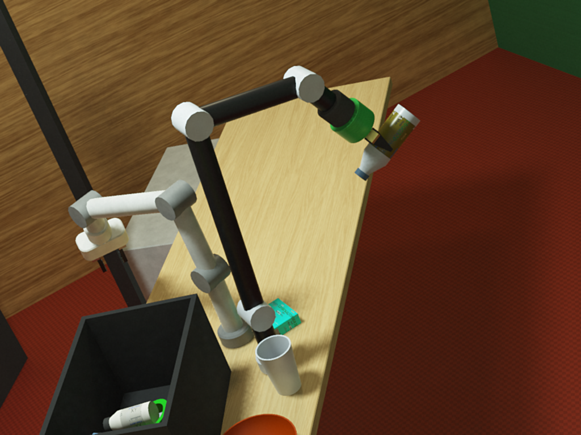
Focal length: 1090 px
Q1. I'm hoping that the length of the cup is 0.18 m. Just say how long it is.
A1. Approx. 0.12 m.

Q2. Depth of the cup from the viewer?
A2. Approx. 2.18 m.

